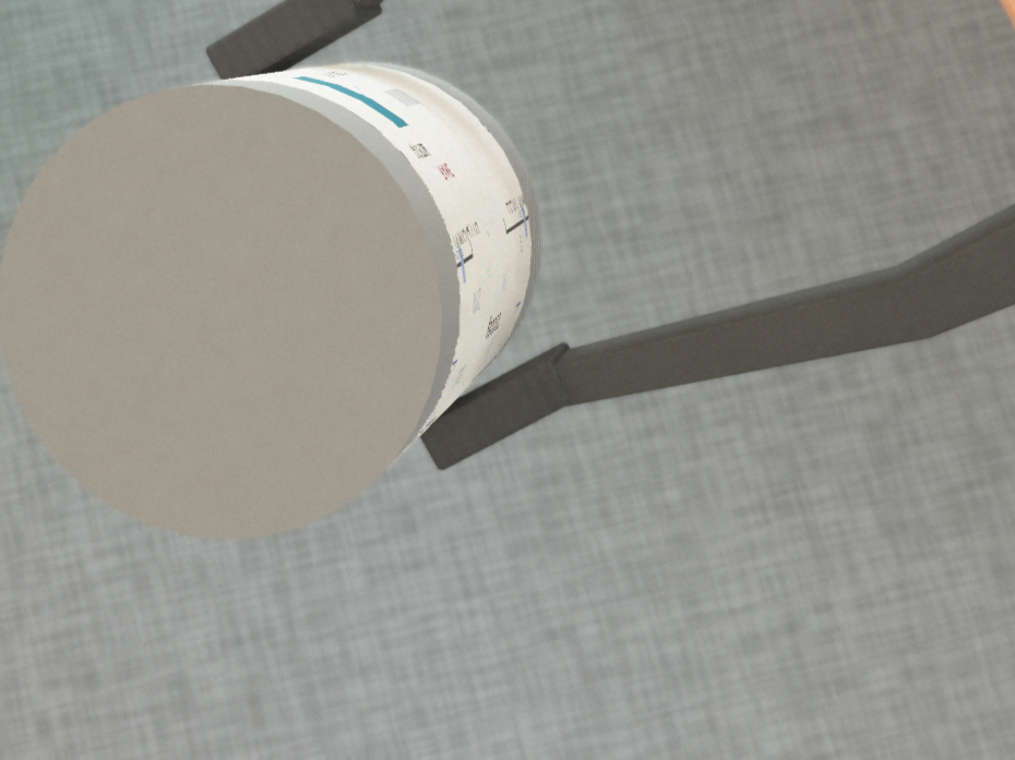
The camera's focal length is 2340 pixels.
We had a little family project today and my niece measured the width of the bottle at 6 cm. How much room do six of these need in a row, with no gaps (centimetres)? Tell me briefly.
That comes to 36 cm.

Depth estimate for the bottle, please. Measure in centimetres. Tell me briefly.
The z-distance from the camera to the bottle is 30.9 cm.

